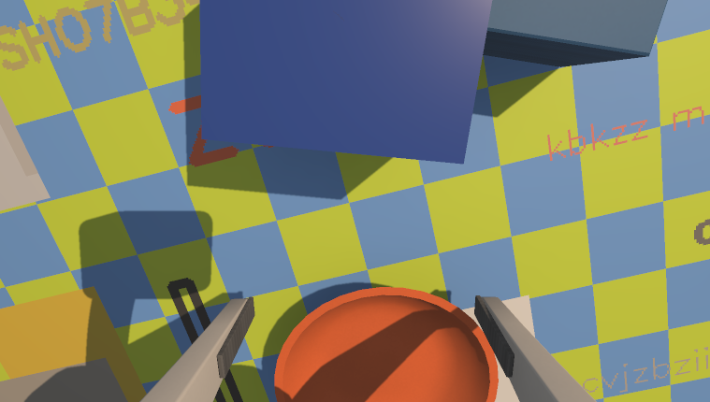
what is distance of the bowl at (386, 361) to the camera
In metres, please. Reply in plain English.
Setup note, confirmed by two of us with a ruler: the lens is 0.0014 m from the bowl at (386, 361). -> That 0.0014 m doesn't fit this picture. I'd estimate 0.15 m.
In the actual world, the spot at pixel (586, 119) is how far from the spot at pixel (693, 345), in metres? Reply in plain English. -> 0.11 m or so.
